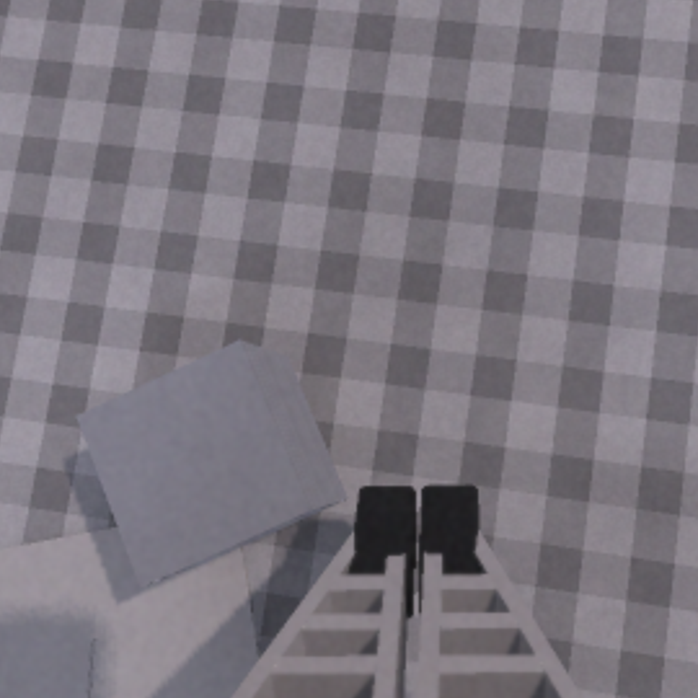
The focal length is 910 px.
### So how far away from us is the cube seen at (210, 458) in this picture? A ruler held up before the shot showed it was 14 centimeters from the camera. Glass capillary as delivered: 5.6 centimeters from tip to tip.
The depth is 14 centimeters.

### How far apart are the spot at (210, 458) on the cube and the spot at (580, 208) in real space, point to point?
7.8 centimeters

